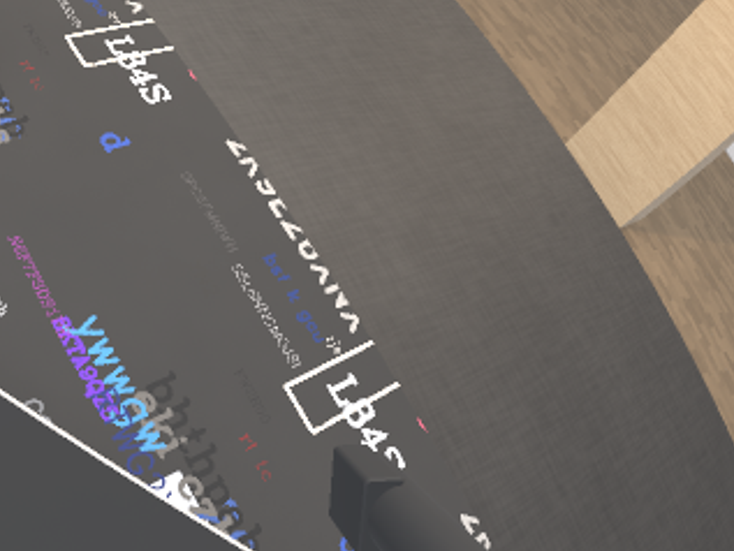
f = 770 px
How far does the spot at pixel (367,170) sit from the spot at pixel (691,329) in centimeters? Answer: About 196.4 cm.
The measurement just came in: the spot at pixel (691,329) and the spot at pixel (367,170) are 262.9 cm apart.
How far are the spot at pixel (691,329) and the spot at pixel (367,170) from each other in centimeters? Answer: 262.9 cm.
